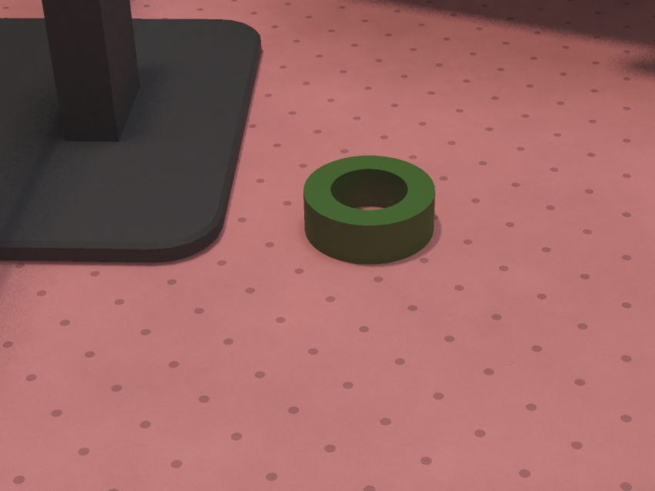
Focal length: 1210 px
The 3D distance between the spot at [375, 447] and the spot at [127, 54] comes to 25.4 cm.
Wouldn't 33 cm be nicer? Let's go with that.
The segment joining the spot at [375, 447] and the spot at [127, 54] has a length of 25.4 cm.
